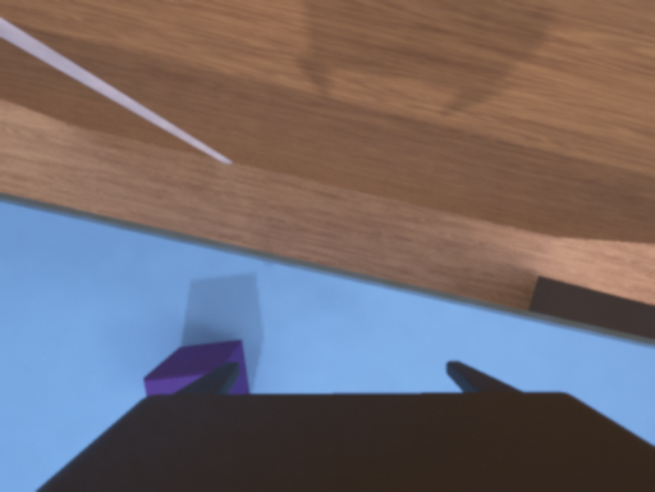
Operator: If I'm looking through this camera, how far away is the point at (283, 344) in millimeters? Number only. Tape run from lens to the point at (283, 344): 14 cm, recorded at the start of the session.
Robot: 140
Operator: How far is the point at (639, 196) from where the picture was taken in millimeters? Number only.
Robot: 299
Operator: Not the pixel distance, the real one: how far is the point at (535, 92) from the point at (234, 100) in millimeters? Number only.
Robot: 249
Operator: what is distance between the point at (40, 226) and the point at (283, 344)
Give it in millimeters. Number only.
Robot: 124
